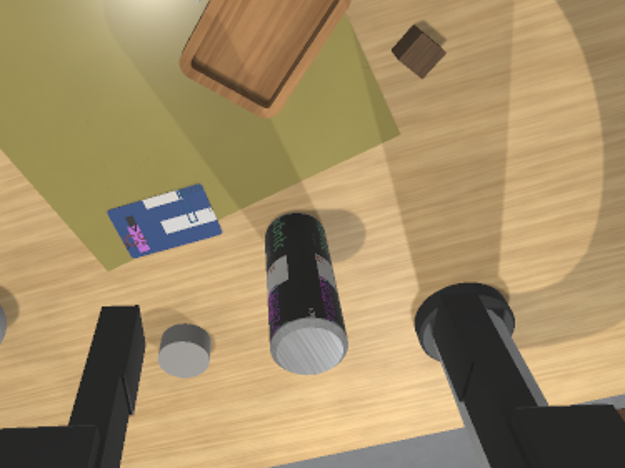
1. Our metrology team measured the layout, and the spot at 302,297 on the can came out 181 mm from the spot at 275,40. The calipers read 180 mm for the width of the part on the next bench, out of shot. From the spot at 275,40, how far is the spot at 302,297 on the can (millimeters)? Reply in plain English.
I get 181 mm.
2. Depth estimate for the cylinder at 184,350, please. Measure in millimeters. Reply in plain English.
The depth is 524 mm.
